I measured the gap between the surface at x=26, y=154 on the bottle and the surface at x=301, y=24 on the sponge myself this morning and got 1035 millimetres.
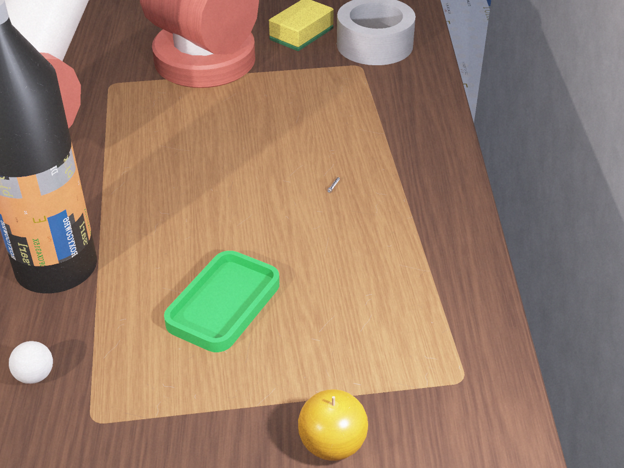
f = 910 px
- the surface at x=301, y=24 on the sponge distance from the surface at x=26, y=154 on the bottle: 1035 millimetres.
